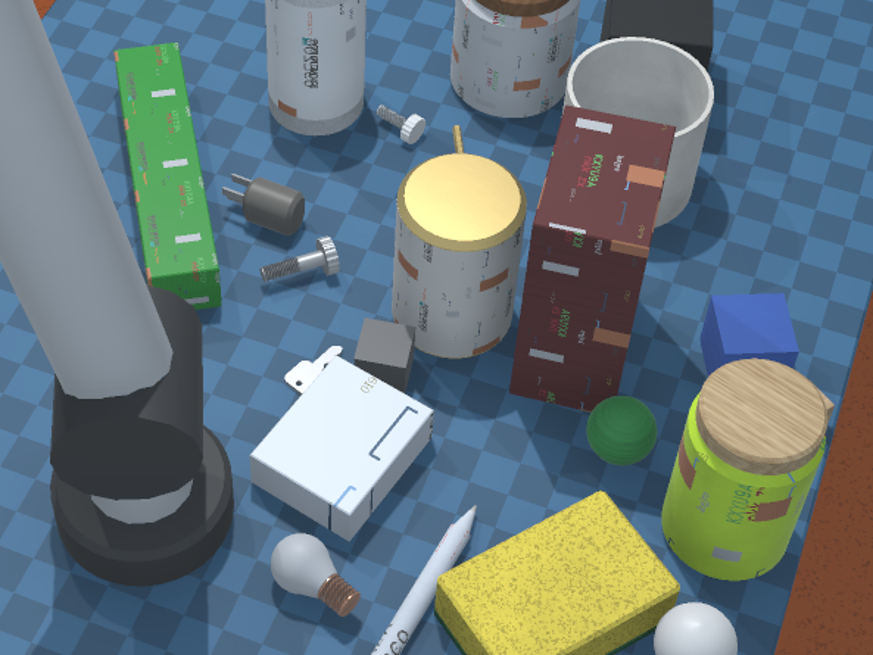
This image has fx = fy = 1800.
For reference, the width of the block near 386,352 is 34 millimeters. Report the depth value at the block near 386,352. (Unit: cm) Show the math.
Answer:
Actual span = 3.4 cm (as stated)
Endpoints: (356, 347), (412, 360)
Span in pixels = √((412 − 356)² + (360 − 347)²) = 57 px
Distance from the camera = focal length × actual span / span in pixels = 1800 × 3.4 / 57 = 107.4 cm
